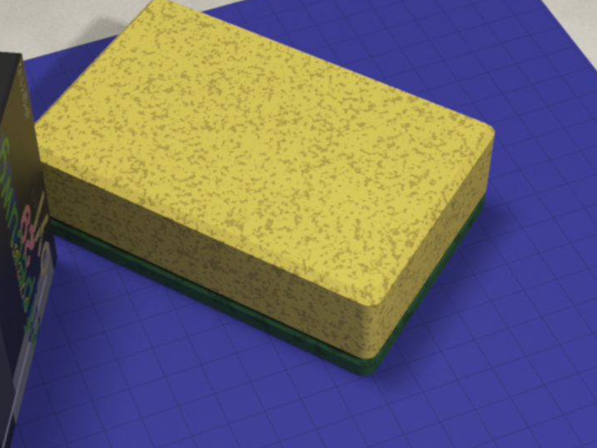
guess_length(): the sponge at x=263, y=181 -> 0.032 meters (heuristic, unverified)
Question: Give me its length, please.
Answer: close to 0.107 meters

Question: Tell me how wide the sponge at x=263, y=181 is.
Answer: Somewhere near 0.071 meters.

